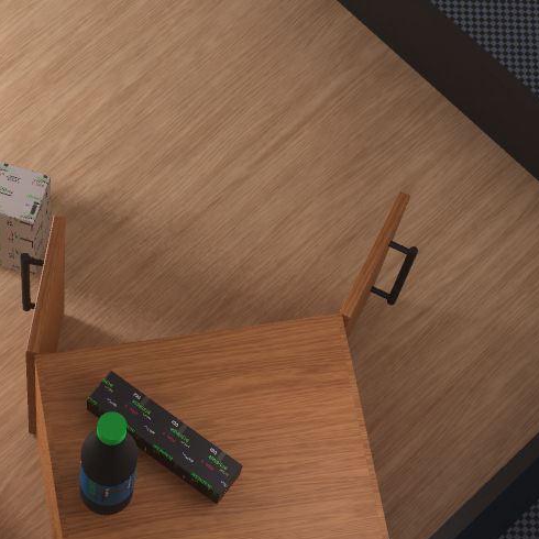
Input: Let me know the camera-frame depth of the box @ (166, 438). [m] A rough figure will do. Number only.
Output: 2.2
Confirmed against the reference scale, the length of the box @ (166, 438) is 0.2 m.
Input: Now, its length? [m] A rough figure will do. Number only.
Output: 0.2
